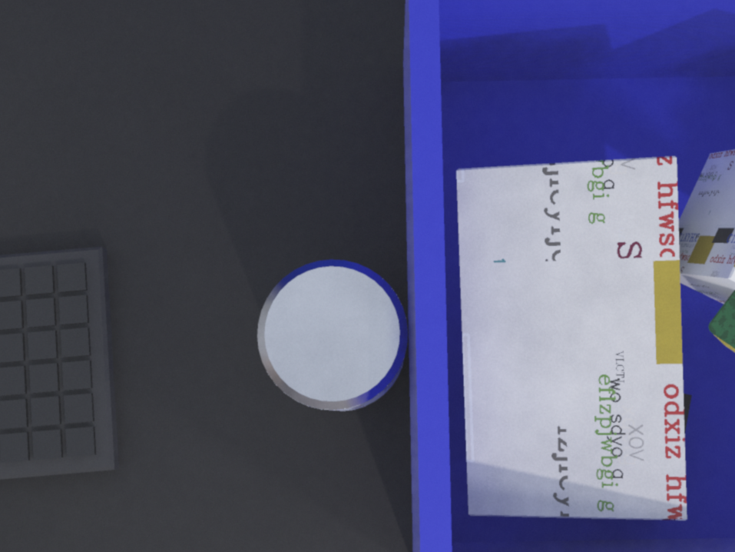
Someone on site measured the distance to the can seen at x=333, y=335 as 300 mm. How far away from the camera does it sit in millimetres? 300
